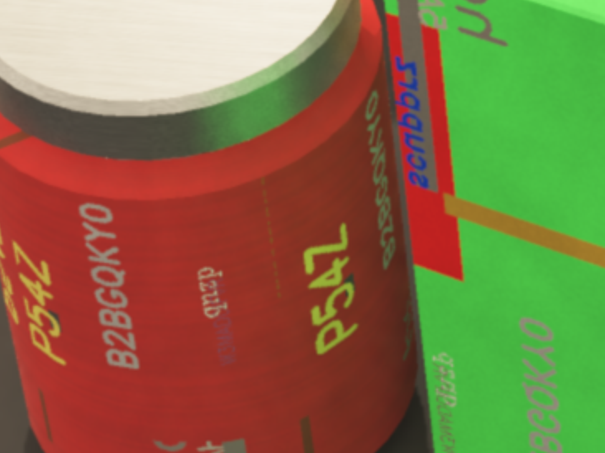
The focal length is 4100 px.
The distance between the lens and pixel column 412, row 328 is 83.6 cm.
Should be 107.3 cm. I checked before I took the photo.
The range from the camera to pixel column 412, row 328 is 107.3 cm.
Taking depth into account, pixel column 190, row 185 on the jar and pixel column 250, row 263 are 3 cm apart.
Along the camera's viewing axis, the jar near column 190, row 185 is 97.7 cm out.
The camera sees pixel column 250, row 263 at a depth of 99.6 cm.
